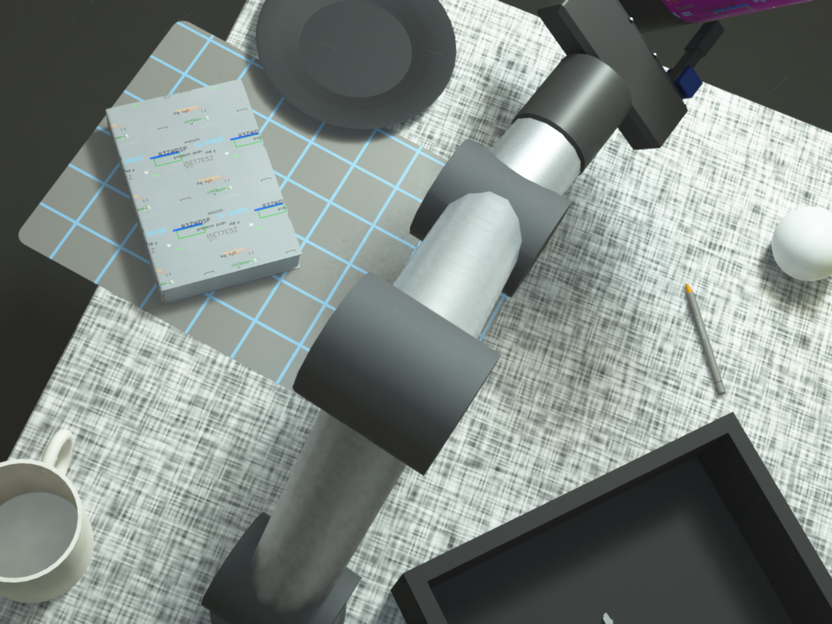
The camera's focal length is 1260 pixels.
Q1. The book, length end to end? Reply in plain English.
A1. The true length of the book, not its pixel size, is 17.9 centimeters.

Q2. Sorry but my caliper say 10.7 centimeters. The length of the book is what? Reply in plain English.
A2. The true length of the book, not its pixel size, is 10.7 centimeters.

